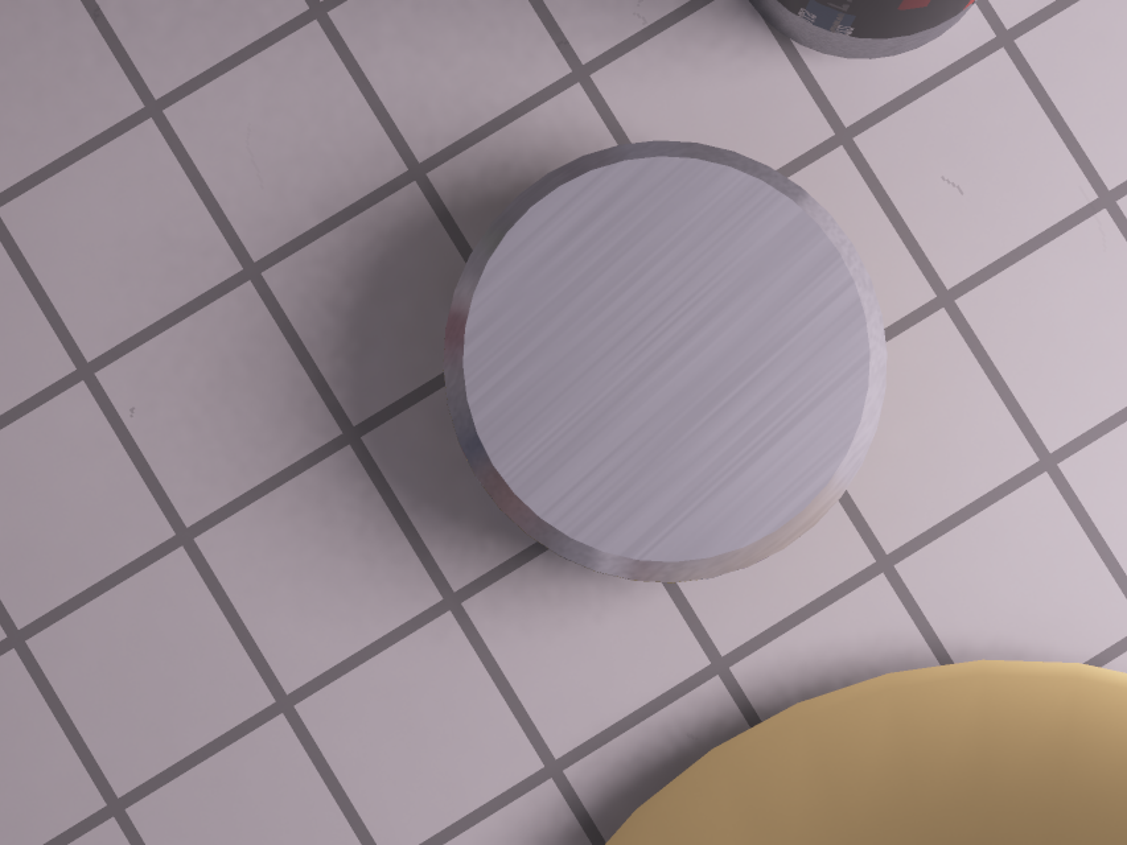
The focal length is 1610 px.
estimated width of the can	0.08 meters
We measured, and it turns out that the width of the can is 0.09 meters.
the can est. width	0.09 meters
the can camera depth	0.33 meters
